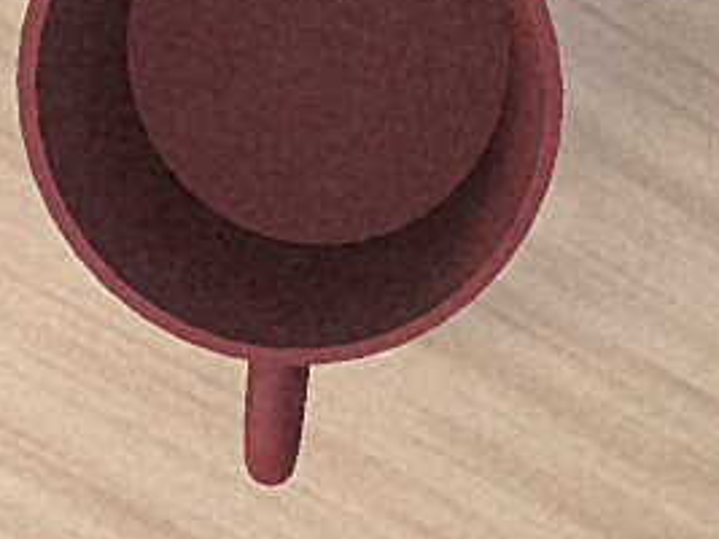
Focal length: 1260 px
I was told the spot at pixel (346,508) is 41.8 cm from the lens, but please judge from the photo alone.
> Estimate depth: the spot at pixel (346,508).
31 cm.
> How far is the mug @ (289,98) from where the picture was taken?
27.9 cm.
